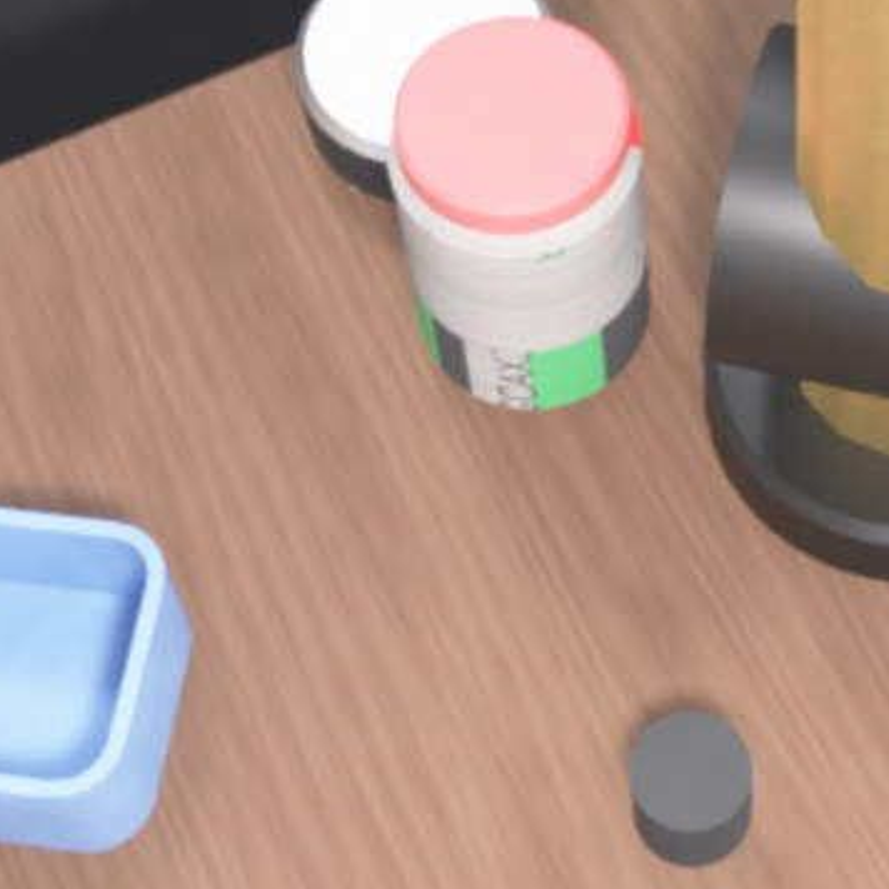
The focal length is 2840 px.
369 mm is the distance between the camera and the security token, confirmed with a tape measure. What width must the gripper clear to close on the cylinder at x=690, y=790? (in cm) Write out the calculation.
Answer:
Distance from the camera ≈ 78.8 cm
Edges: (630, 790), (750, 790)
Apparent span = 750 − 630 = 120 px
Physical span = distance from the camera × apparent span / focal length = 78.8 × 120 / 2840 = 3.3 cm
